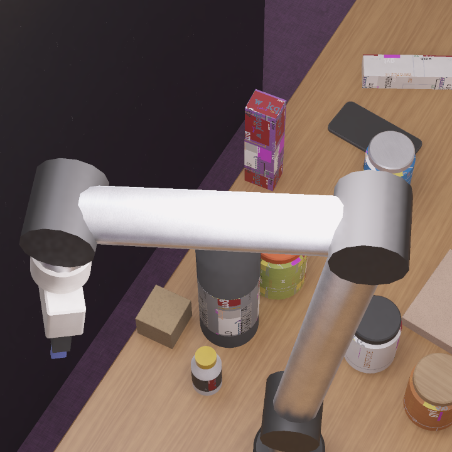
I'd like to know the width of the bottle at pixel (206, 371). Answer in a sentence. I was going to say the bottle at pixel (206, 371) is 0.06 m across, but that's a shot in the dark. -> The width of the bottle at pixel (206, 371) is 0.04 m.
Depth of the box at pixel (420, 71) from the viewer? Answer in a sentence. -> Seen from the camera, the box at pixel (420, 71) lies at a depth of 2.03 m.
